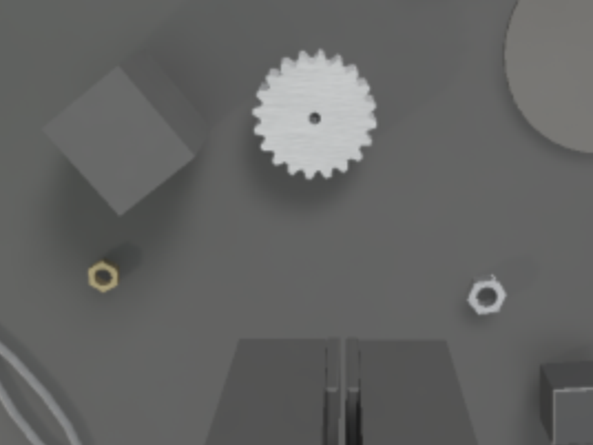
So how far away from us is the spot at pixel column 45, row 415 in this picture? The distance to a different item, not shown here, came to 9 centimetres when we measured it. Depth: 47.2 centimetres.
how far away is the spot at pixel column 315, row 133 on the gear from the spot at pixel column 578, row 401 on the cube Looks like 17.7 centimetres.
